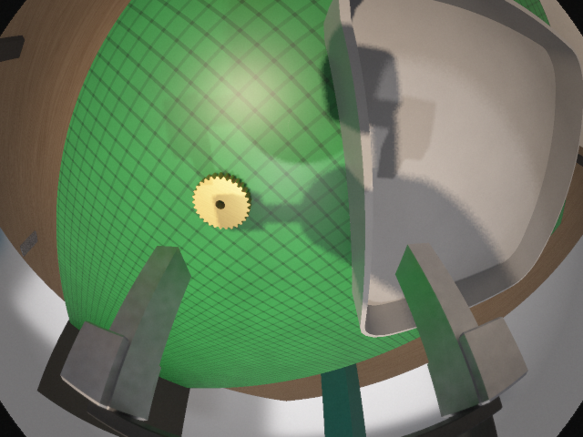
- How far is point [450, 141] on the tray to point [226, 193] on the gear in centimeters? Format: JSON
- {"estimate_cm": 17}
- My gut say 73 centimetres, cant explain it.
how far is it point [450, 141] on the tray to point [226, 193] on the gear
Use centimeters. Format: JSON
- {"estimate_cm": 17}
